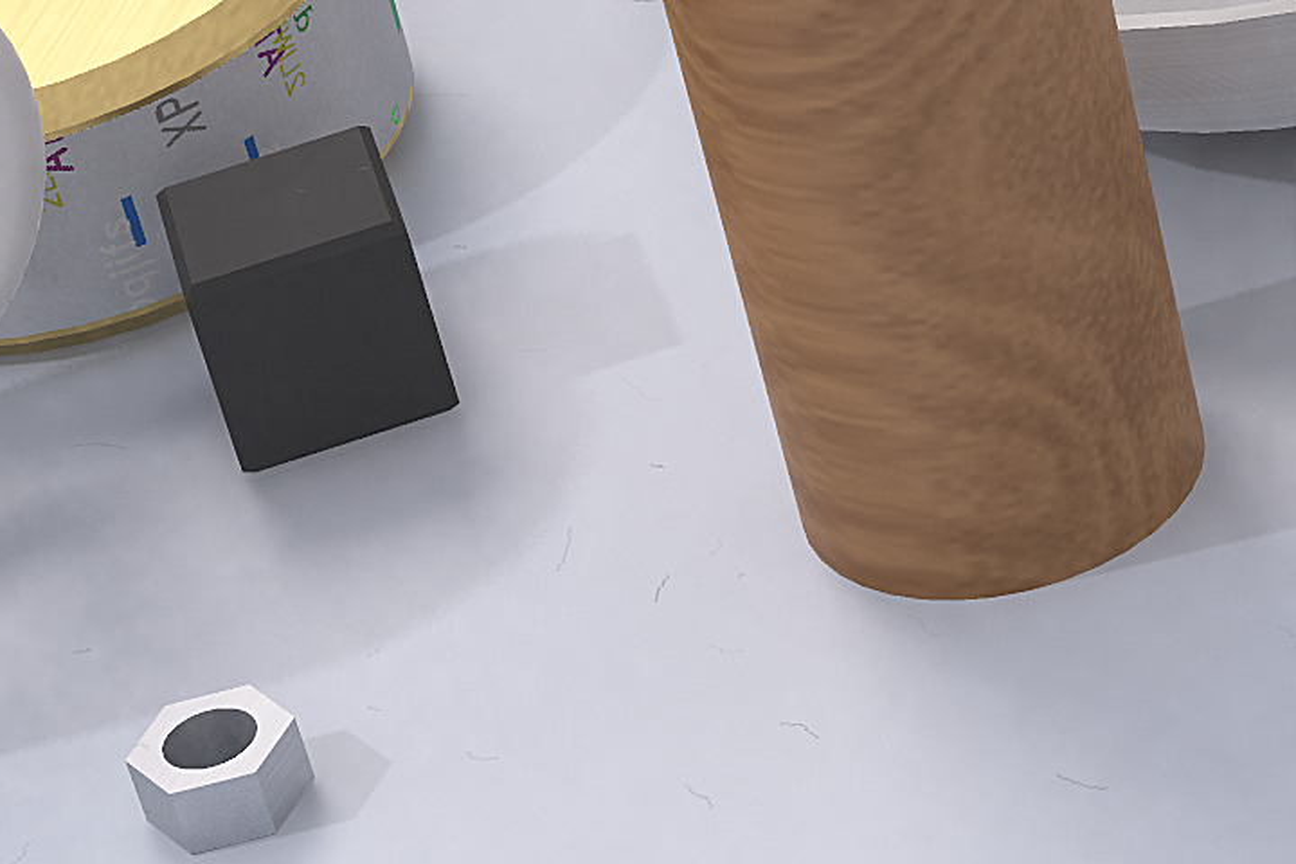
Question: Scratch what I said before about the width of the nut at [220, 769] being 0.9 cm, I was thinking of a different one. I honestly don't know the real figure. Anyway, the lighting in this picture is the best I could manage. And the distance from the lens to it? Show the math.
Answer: True size ≈ 1.8 cm
Endpoints: (136, 791), (305, 747)
Apparent size = √((305 − 136)² + (791 − 747)²) = 175 px
Focal length ≈ 5490 px
Depth = focal length × true size / apparent size = 5490 × 1.8 / 175 = 56.5 cm
